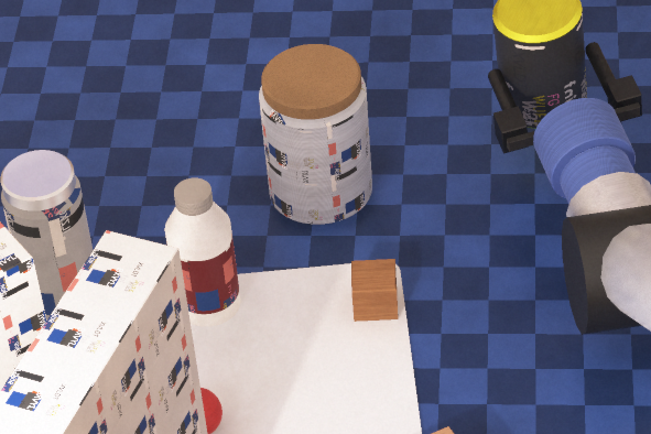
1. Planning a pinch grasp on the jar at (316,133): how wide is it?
I'd estimate 0.3 feet.
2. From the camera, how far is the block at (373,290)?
Its depth is about 5.8 feet.
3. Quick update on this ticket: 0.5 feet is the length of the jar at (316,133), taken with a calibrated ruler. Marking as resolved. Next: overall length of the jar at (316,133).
The stated value is 0.5 feet.
